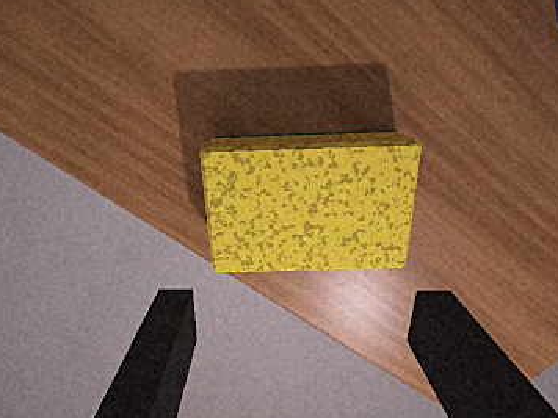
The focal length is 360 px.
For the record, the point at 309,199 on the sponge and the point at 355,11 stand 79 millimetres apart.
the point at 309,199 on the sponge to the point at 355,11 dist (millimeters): 79
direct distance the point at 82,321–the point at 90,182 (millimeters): 889
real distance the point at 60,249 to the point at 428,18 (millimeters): 903
